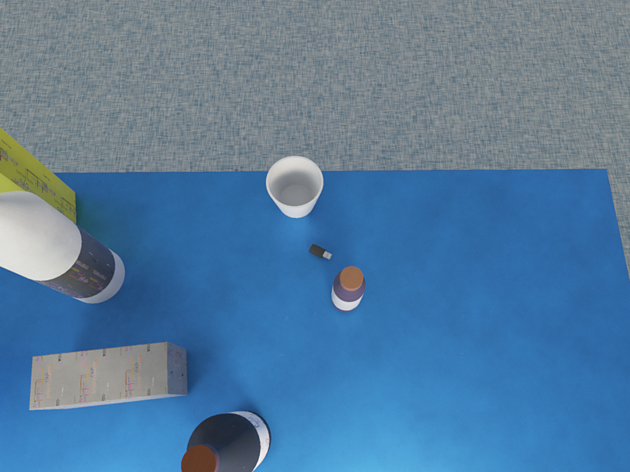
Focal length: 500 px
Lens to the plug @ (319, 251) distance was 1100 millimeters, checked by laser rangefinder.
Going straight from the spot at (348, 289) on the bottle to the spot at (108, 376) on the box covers 454 millimeters.
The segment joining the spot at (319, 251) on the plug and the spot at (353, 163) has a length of 1262 millimeters.
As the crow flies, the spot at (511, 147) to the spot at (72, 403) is 2085 millimeters.
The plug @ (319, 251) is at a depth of 1100 millimeters.
